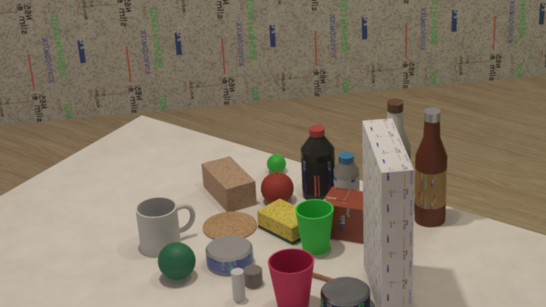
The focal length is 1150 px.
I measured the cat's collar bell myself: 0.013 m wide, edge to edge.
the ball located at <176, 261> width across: 0.07 m
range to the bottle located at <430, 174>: 2.12 m
